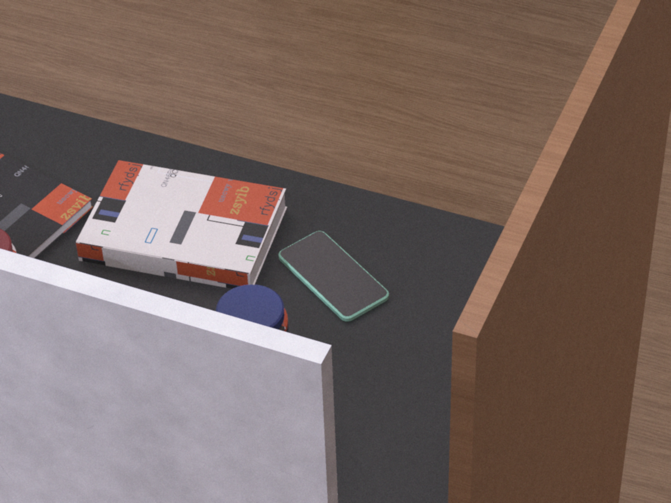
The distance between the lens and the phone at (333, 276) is 2.27m.
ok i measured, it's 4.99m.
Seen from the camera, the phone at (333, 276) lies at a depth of 4.99m.
